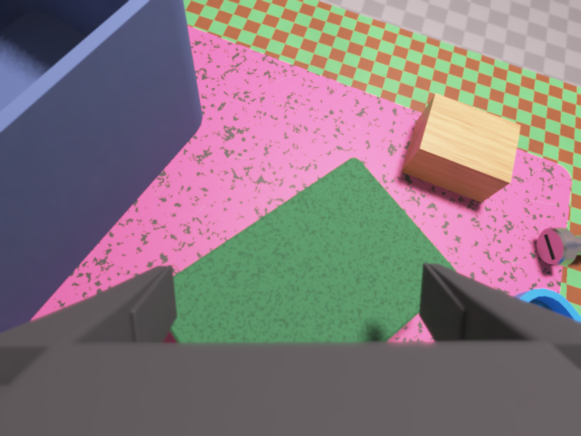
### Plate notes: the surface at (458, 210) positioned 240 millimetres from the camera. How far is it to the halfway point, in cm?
That comes to 12 centimeters.

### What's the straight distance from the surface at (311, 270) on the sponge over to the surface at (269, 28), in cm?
It comes to 18.5 centimeters.

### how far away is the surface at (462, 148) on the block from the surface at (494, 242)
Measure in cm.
It comes to 6 centimeters.

